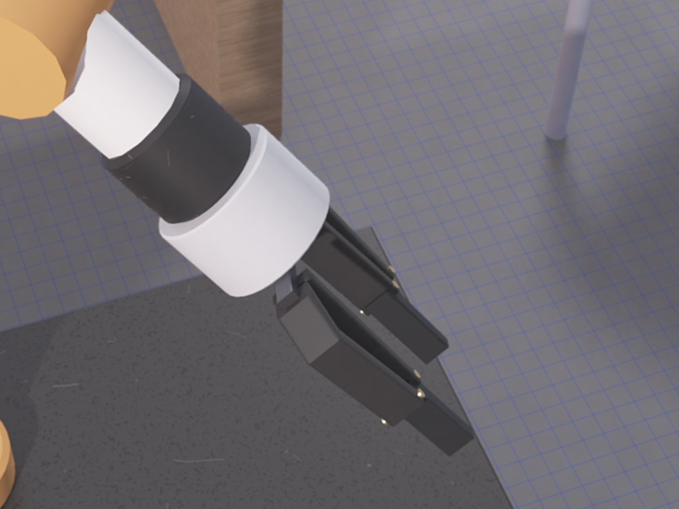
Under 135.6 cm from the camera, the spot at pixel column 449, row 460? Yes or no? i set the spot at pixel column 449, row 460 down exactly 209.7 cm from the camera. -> no
